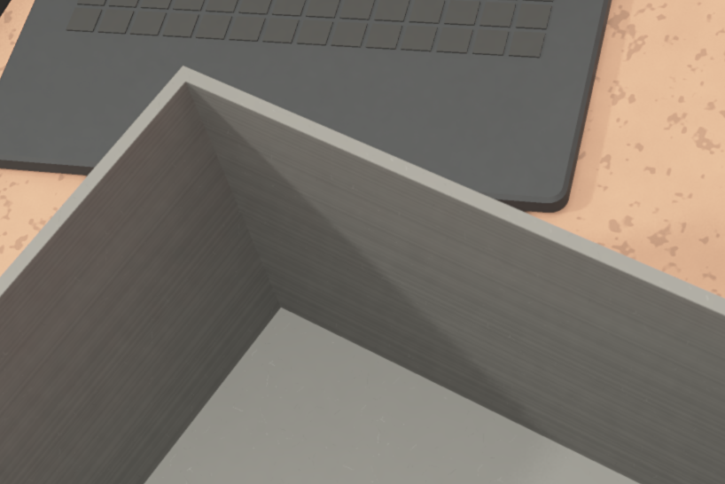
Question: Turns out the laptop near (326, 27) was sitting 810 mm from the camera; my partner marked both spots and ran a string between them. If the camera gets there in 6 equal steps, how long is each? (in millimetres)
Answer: Going by the figure you gave, it's 135 mm.

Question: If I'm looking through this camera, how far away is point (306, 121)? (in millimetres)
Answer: 600 mm from the camera.

